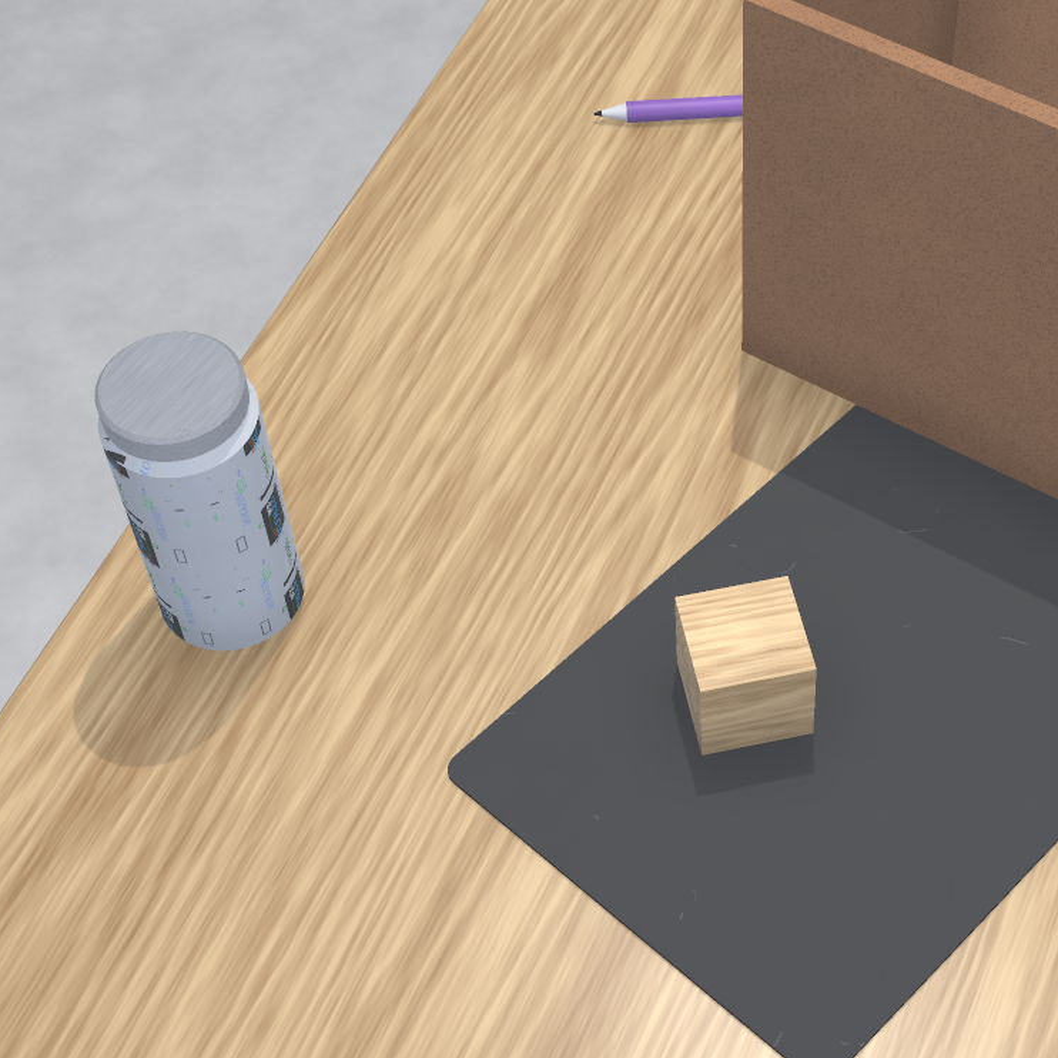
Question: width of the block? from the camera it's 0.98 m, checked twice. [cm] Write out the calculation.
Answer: Depth = 98.0 cm (as stated)
Opposite edges: (681, 677), (810, 651)
Apparent size = sqrt((810 - 681)^2 + (677 - 651)^2) = 132 px
Focal length: about 2290 px
Actual size = depth * apparent size / focal length = 98.0 * 132 / 2290 = 5.6 cm
